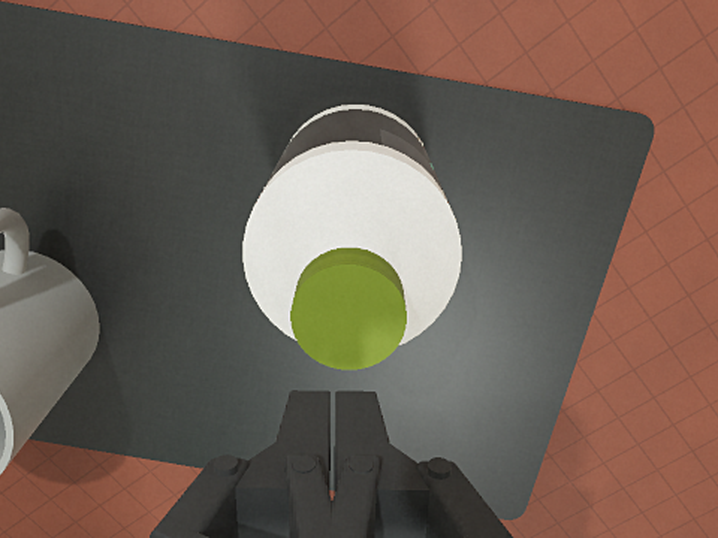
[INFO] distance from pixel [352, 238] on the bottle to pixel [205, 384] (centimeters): 19
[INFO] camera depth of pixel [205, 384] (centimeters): 35
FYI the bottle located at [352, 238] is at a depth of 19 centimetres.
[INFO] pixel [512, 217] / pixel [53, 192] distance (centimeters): 22
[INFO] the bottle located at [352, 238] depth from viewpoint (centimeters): 19
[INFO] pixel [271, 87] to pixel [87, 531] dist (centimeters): 28
